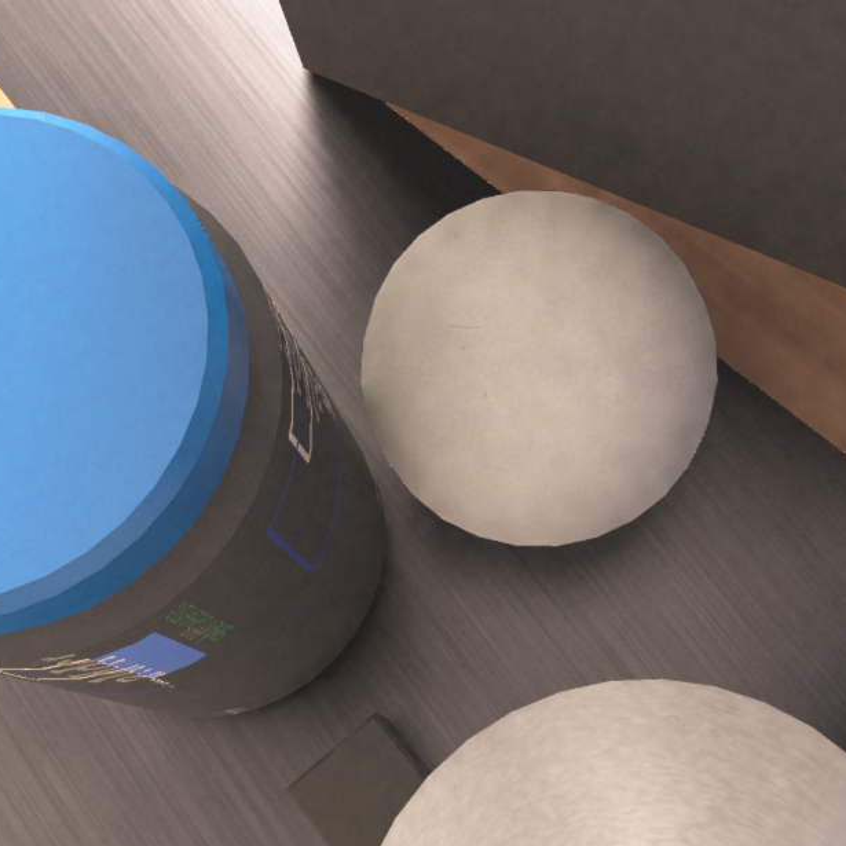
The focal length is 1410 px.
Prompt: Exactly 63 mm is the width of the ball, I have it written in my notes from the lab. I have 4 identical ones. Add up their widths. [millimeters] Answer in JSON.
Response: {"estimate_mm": 252}

